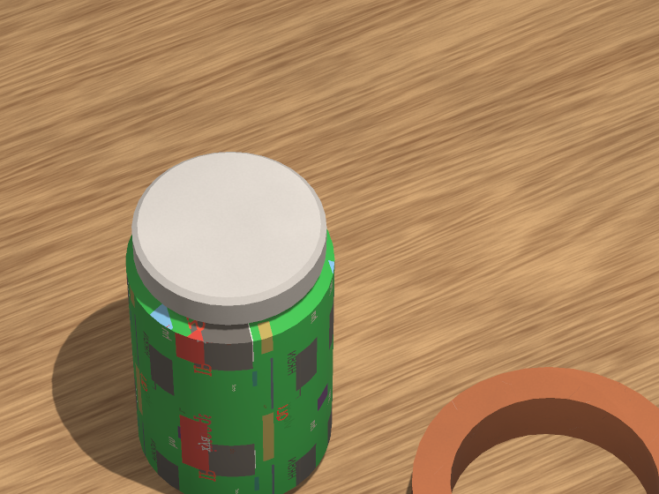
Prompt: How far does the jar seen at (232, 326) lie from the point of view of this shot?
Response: 102.5 cm

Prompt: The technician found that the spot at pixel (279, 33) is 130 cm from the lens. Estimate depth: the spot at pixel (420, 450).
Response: 114 cm

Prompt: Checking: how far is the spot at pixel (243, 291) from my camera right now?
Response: 105.1 cm

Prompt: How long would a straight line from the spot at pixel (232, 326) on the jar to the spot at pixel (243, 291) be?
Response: 1.7 cm

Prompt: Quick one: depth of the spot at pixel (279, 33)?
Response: 130 cm

